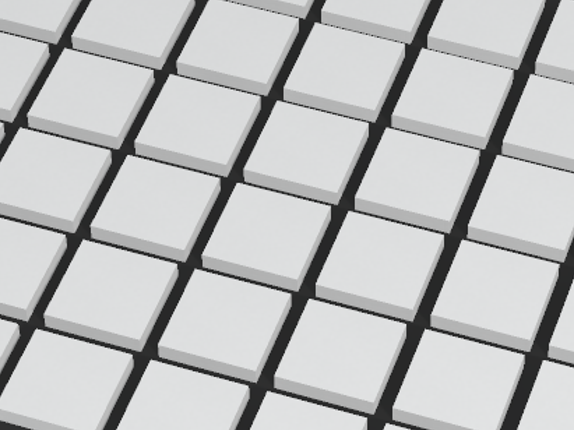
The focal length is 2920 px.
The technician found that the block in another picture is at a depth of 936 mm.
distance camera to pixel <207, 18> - 495 mm
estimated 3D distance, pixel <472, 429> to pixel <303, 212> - 50 mm
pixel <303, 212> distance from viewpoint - 467 mm
